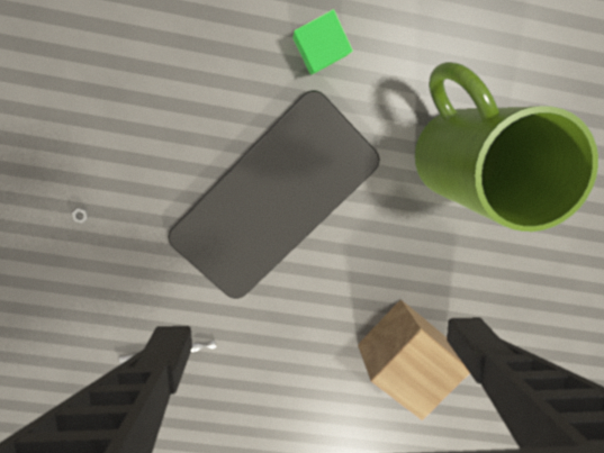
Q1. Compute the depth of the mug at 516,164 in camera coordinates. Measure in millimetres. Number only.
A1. 309

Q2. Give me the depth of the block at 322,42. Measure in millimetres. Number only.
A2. 283

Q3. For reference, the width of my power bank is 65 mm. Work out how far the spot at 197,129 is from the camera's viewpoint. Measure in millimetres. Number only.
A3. 319

